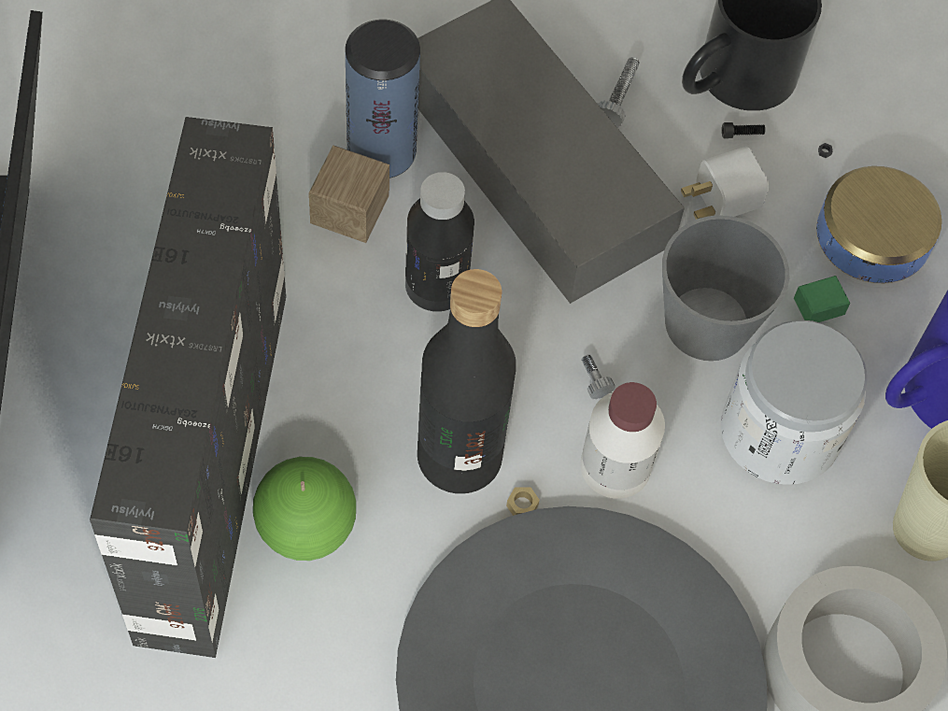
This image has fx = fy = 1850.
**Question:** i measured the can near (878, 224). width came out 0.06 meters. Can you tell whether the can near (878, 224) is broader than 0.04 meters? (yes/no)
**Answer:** yes

